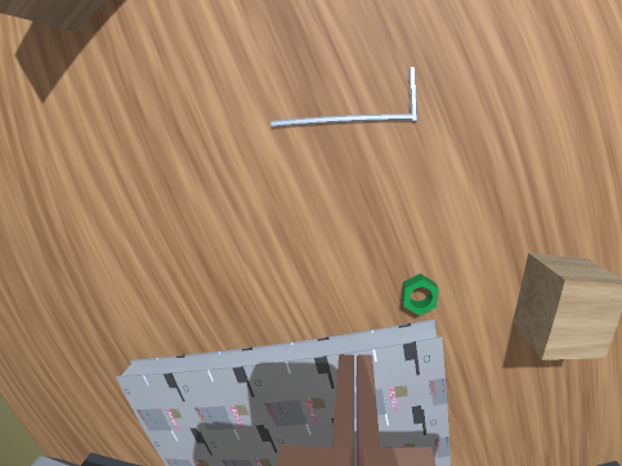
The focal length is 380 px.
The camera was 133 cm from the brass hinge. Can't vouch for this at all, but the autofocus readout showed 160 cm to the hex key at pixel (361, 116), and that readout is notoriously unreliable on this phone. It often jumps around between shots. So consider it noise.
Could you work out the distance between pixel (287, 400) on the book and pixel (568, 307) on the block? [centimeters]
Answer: approximately 16.8 cm
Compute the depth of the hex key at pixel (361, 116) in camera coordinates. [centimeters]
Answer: approximately 19.2 cm
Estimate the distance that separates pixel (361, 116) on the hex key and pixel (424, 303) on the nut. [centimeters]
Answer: approximately 11 cm
